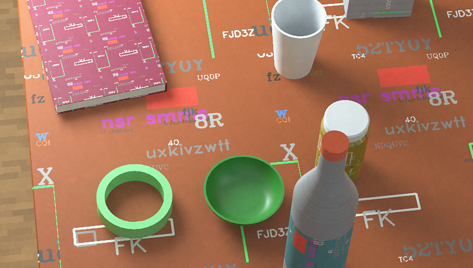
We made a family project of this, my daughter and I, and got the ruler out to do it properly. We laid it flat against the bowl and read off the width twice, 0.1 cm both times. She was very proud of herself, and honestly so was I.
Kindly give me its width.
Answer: 0.1 cm can't be right. It looks like about 0.1m.
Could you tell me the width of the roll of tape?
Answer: 0.1m
